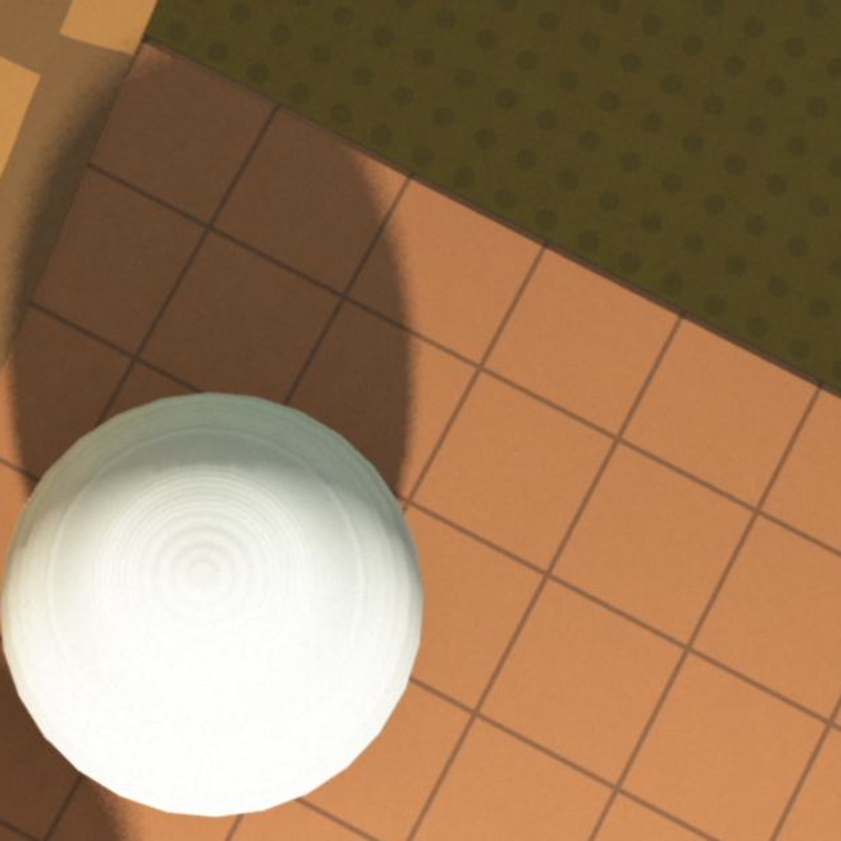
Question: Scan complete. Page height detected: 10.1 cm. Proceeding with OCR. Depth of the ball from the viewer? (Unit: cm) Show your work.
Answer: Actual size ≈ 5.5 cm
Edge pixels: (62, 753), (359, 455)
Apparent size = sqrt((359 - 62)^2 + (753 - 455)^2) = 421 px
Focal length ≈ 2200 px
Depth = focal length * actual size / apparent size = 2200 * 5.5 / 421 = 28.7 cm
